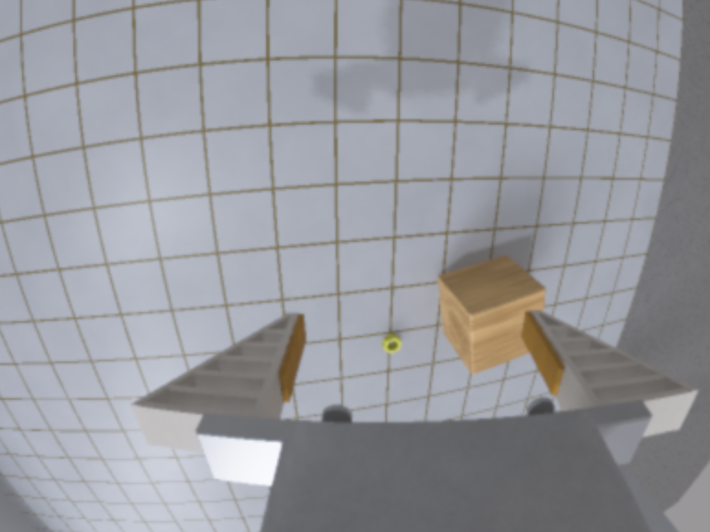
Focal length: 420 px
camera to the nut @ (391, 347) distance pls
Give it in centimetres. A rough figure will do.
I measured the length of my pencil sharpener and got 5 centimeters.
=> 31
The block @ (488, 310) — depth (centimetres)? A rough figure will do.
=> 25
